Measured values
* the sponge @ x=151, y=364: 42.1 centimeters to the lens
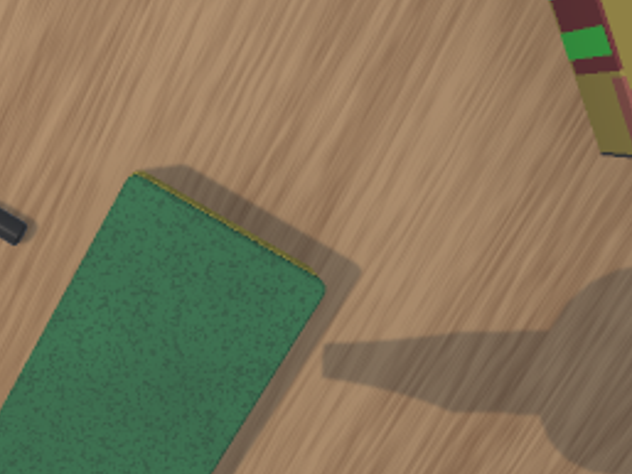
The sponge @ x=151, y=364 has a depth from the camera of 42.1 centimeters.
